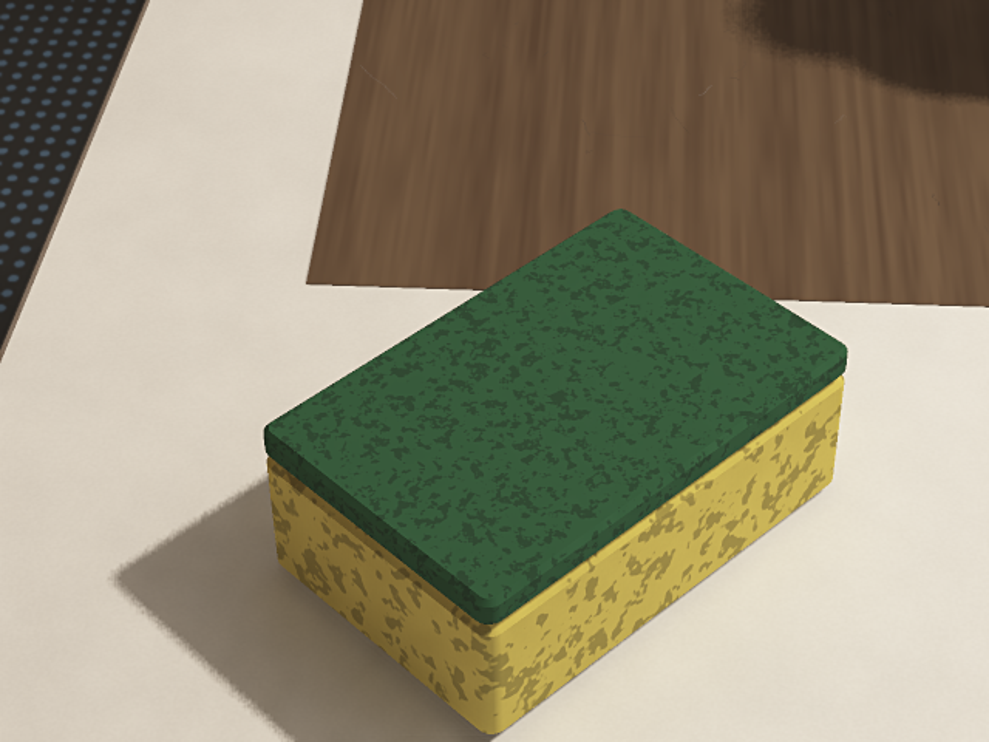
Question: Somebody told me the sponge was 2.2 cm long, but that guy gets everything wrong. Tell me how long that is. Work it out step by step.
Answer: Depth ≈ 40.4 cm
Edge pixels: (338, 612), (761, 293)
Size in pixels = sqrt((761 - 338)^2 + (612 - 293)^2) = 530 px
Focal length ≈ 2270 px
True size = depth * size in pixels / focal length = 40.4 * 530 / 2270 = 9.4 cm
